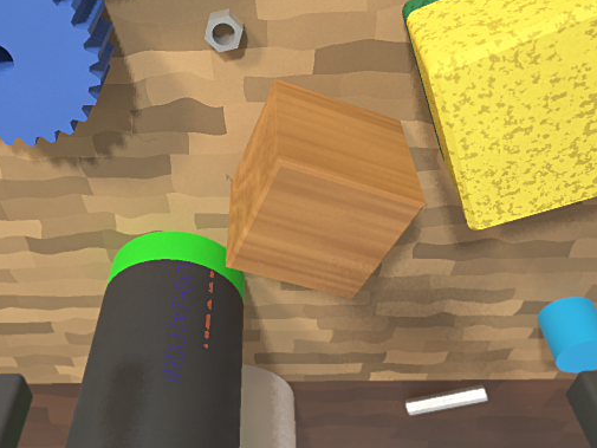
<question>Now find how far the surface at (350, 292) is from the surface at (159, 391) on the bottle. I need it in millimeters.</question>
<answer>approximately 66 mm</answer>
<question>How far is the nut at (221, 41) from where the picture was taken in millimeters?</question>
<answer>approximately 163 mm</answer>
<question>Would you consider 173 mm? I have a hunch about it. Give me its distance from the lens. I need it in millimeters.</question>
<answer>approximately 163 mm</answer>
